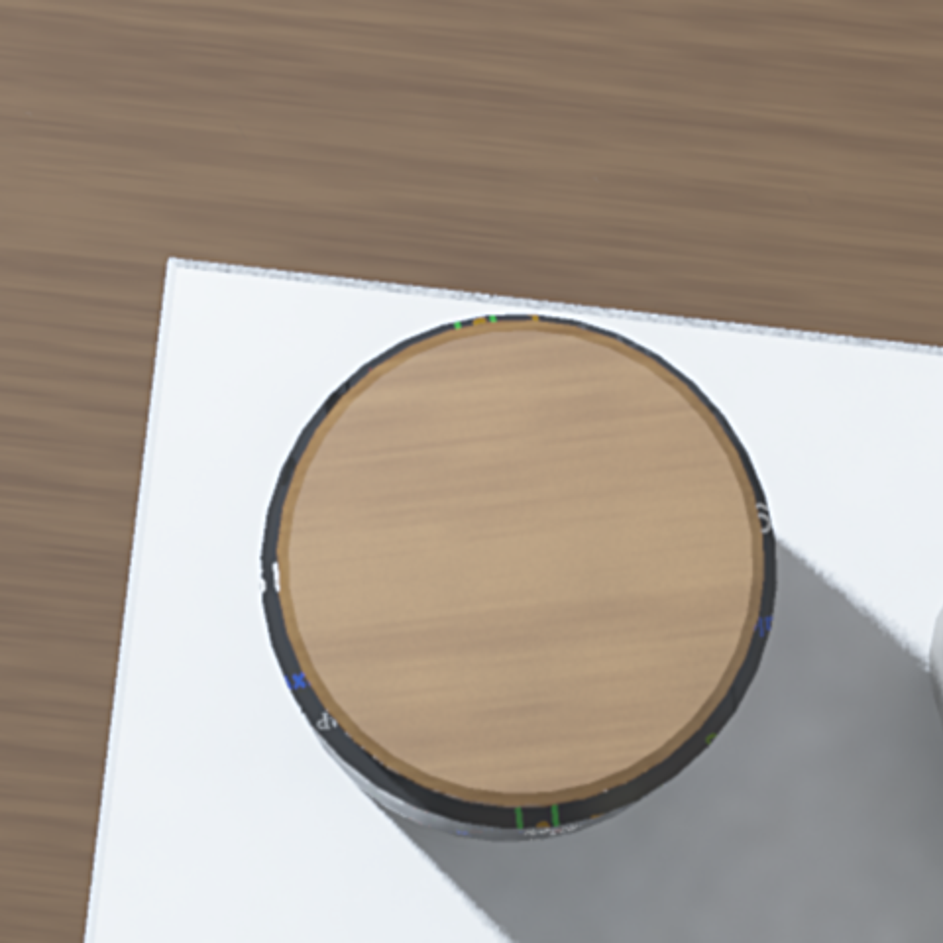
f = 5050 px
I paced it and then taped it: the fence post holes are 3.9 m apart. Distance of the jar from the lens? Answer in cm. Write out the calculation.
True size ≈ 8.8 cm
Edges: (298, 709), (735, 436)
Size in the image = sqrt((735 - 298)^2 + (709 - 436)^2) = 515 px
Depth = focal length * true size / size in the image = 5050 * 8.8 / 515 = 86.3 cm
